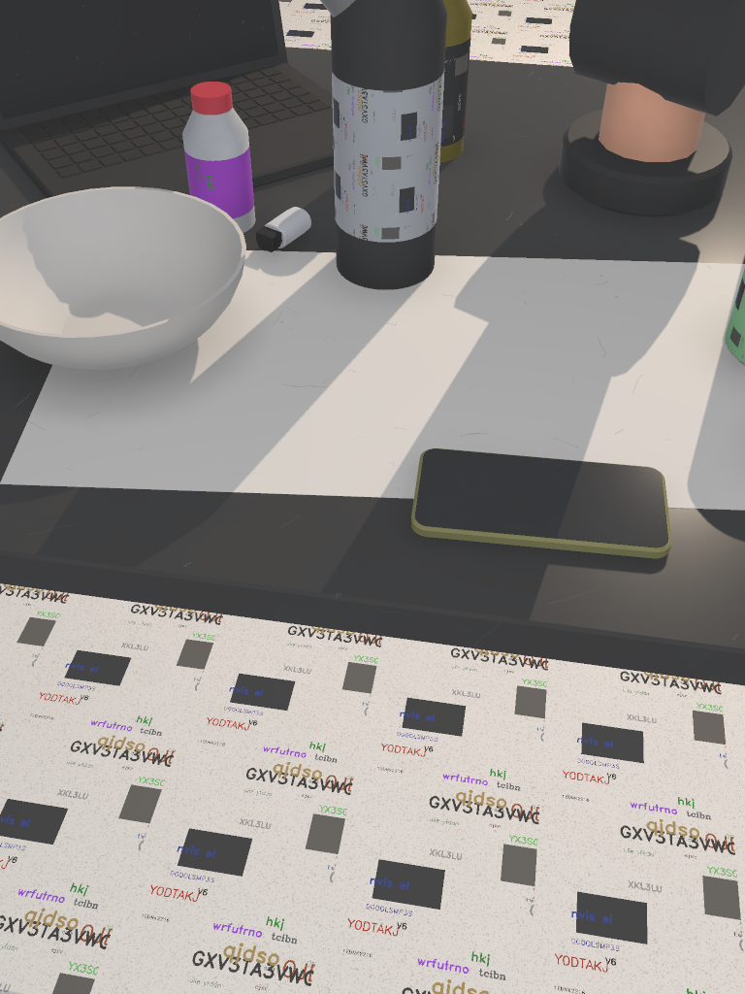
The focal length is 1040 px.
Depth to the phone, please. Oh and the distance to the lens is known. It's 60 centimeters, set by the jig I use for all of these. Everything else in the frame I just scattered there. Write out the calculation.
Distance from the camera ≈ 60.0 cm, as given
So the depth is 60.0 cm.
